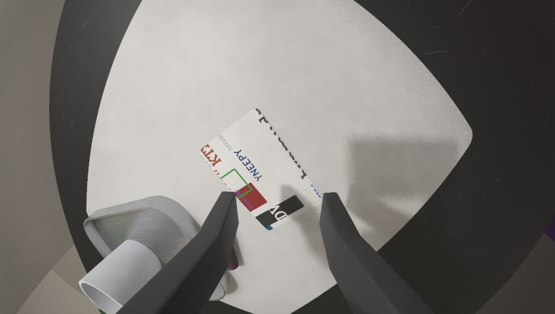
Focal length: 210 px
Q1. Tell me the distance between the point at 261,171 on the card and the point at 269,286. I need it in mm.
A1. 139 millimetres

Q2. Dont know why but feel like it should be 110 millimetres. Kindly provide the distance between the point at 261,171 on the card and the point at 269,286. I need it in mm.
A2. 139 millimetres

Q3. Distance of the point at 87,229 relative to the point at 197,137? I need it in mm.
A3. 199 millimetres

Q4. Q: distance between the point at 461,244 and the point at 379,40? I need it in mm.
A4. 259 millimetres

